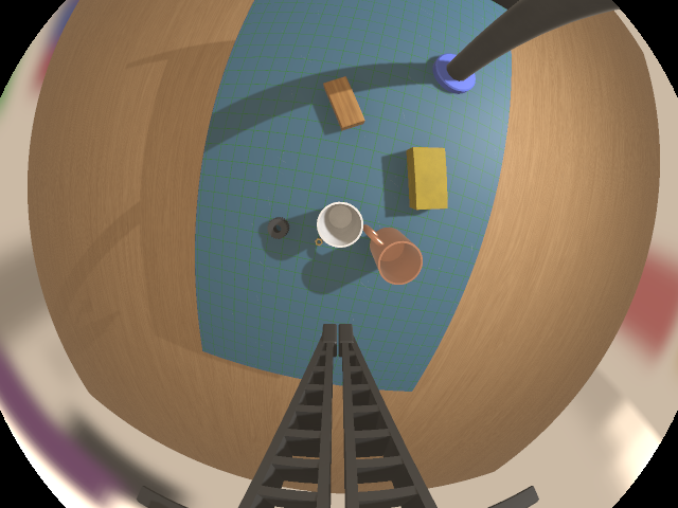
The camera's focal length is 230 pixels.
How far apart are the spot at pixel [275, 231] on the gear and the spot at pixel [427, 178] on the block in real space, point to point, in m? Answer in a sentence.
I get 0.287 metres.
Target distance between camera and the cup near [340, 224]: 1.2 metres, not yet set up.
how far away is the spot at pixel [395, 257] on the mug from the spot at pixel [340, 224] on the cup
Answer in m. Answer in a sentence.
The distance is about 0.125 metres.
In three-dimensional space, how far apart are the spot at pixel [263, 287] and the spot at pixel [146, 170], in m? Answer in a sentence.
My estimate is 1.302 metres.
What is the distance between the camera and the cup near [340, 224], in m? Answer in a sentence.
Its depth is about 0.425 metres.
